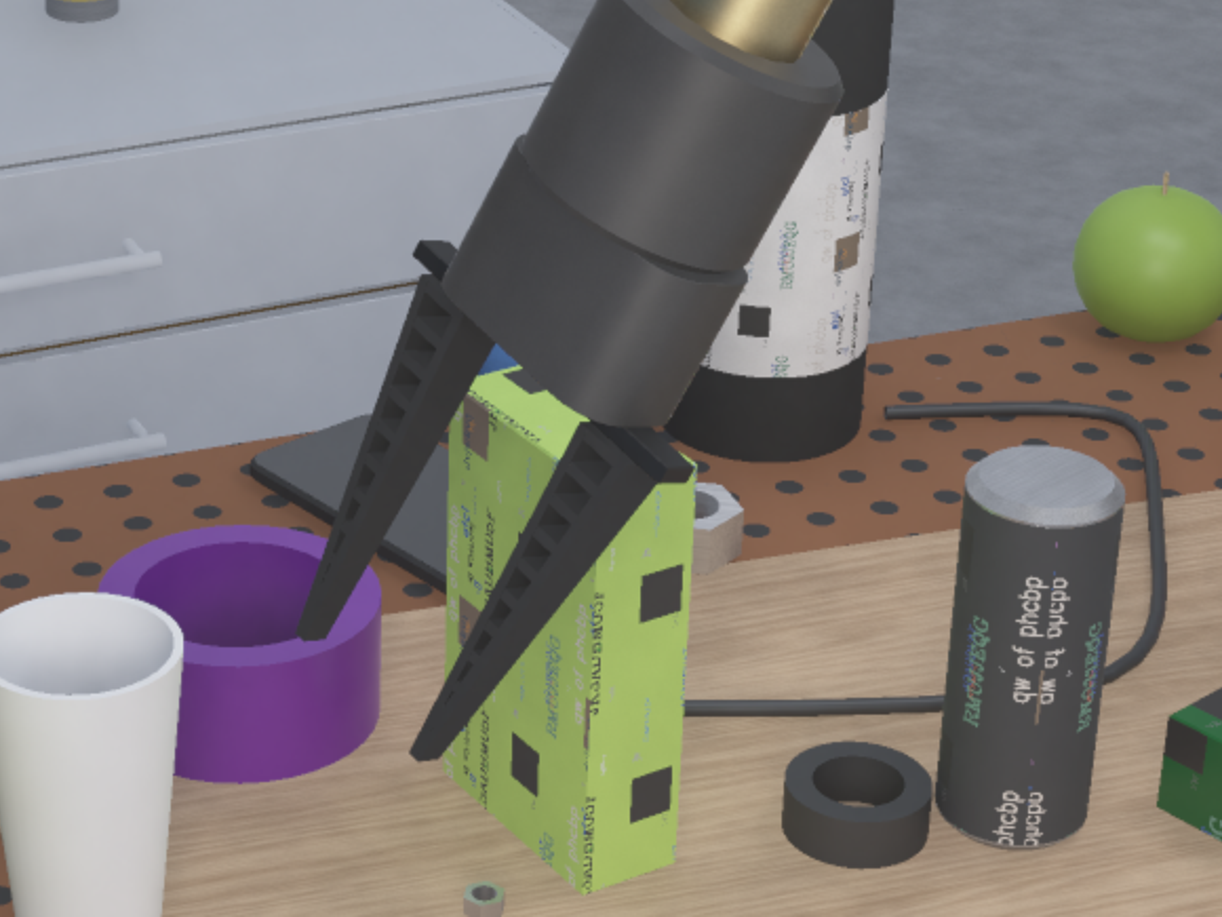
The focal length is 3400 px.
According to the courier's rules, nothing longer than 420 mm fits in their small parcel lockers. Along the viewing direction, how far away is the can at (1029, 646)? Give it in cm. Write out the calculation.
True size ≈ 14.0 cm
Endpoints: (1002, 849), (1050, 447)
Size in pixels = √((1050 − 1002)² + (849 − 447)²) = 405 px
Depth = focal length × true size / size in pixels = 3400 × 14.0 / 405 = 117.5 cm
